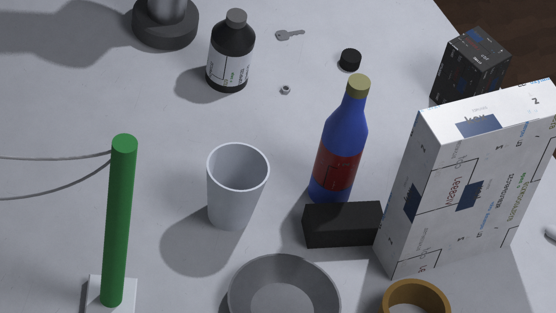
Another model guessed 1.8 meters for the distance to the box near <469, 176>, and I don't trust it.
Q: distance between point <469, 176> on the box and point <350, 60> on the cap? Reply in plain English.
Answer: Measured in 3D, the distance from point <469, 176> on the box to point <350, 60> on the cap is 0.42 meters.
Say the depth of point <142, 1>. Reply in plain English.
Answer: The z-distance from the camera to point <142, 1> is 2.05 meters.
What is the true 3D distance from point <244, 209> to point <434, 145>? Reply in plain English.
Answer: The straight-line distance between point <244, 209> and point <434, 145> is 0.3 meters.
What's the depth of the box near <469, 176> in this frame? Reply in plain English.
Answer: The box near <469, 176> is at a depth of 1.69 meters.
